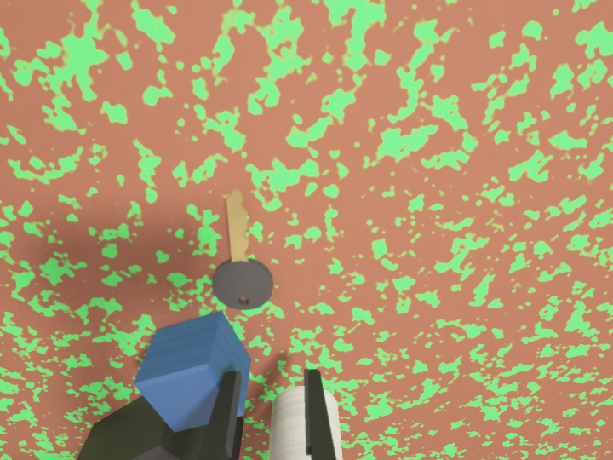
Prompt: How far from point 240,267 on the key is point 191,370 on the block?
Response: 0.037 metres

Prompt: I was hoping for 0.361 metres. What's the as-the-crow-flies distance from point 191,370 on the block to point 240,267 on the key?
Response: 0.037 metres

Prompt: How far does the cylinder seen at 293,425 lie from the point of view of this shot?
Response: 0.16 metres

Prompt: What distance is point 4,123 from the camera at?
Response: 0.117 metres

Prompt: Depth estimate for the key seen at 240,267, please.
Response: 0.14 metres

